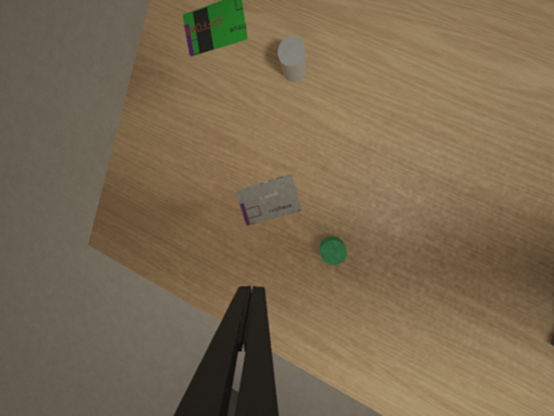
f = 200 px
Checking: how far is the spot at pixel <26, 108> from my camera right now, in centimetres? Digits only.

139.7

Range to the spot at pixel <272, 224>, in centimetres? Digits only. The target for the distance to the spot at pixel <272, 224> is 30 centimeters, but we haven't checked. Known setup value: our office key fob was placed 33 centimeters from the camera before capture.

28.8

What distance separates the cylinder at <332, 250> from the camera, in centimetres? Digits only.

25.5

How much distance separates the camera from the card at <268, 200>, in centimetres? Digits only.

28.3

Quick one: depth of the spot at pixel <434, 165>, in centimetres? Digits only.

23.9

